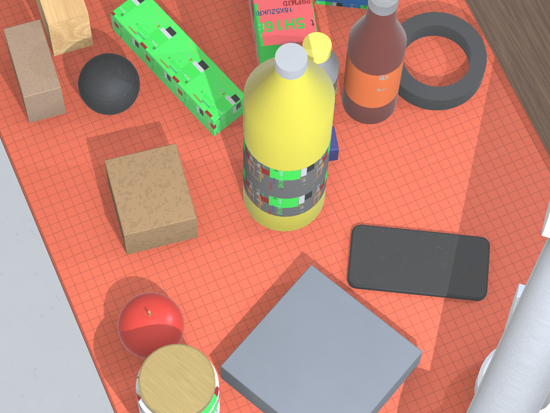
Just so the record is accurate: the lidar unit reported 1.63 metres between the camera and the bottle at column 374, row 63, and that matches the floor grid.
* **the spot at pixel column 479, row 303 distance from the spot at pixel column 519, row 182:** 0.13 metres
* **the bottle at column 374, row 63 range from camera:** 1.63 metres
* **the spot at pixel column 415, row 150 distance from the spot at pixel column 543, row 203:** 0.13 metres
